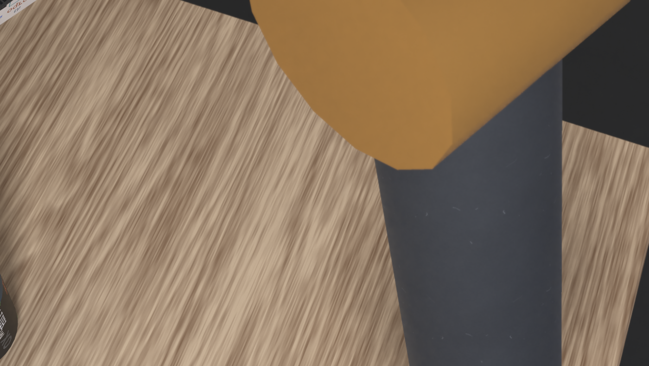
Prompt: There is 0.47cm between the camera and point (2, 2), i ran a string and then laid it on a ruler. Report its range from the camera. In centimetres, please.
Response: About 77.7cm, going by the photo. Is 0.47cm a typo?

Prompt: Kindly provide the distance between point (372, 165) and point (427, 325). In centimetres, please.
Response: 41.6cm

